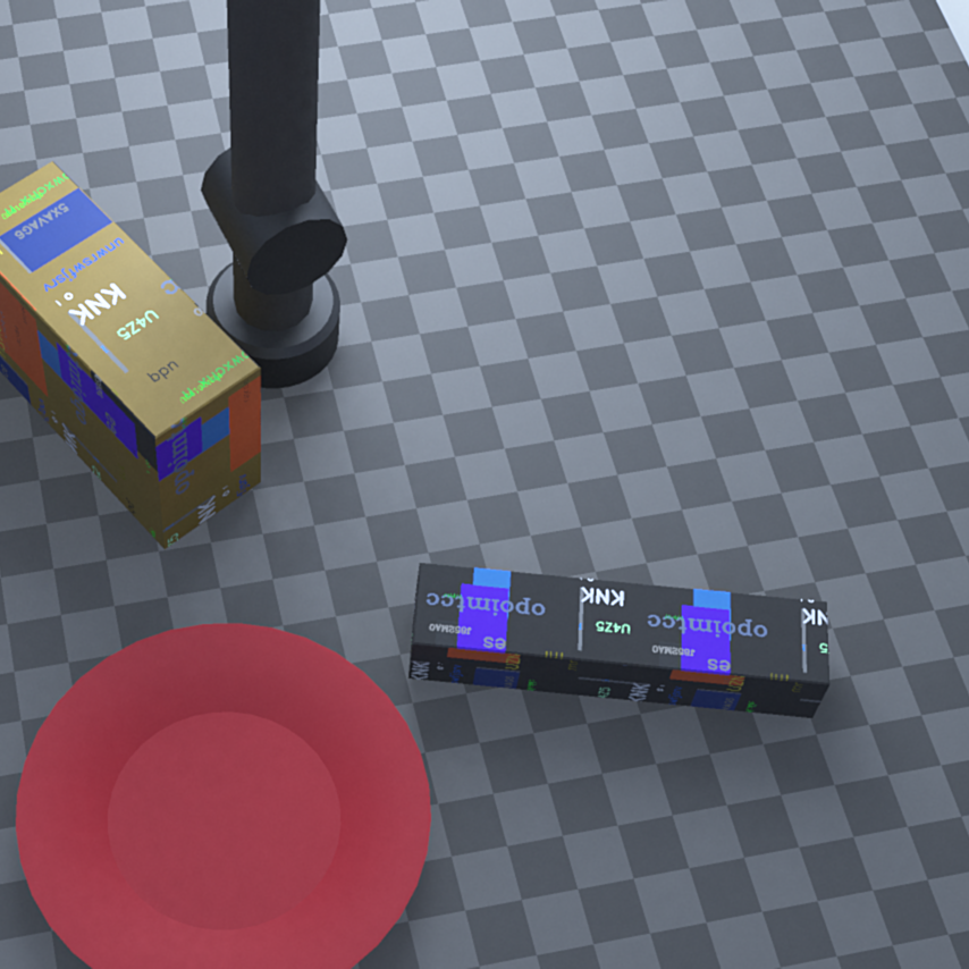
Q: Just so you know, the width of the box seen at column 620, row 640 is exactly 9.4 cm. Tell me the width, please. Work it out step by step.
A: Actual size = 9.4 cm, as given
There's nothing to calculate: the width is 9.4 cm.
